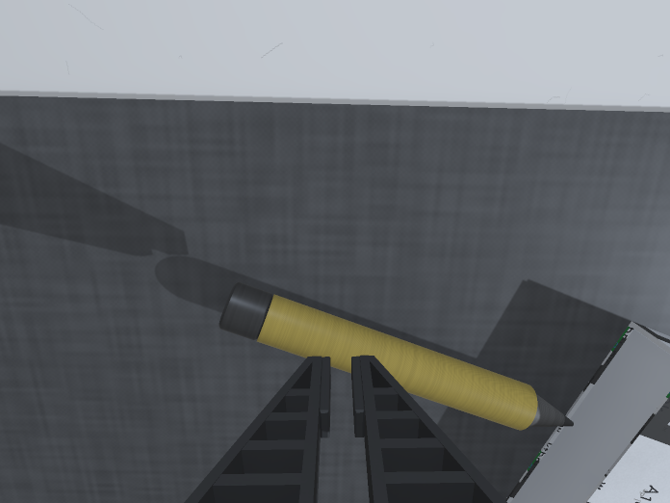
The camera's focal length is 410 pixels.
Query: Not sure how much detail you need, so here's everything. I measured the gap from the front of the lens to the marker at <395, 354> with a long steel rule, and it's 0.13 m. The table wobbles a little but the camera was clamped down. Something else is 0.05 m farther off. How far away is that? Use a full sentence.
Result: It works out to 0.18 m.
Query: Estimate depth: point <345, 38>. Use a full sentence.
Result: Relative to the camera, point <345, 38> sits at a depth of 0.116 m.
